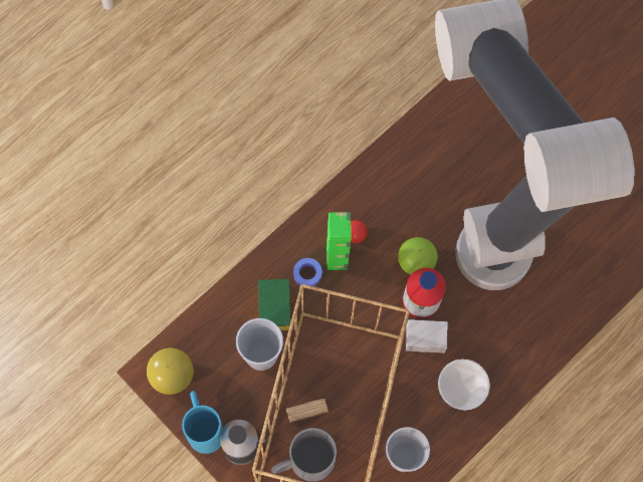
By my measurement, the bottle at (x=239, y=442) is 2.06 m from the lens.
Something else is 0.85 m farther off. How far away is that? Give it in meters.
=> That comes to 2.91 m.
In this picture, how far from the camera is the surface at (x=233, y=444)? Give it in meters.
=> 2.08 m.
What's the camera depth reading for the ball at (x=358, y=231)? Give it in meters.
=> Depth: 2.28 m.
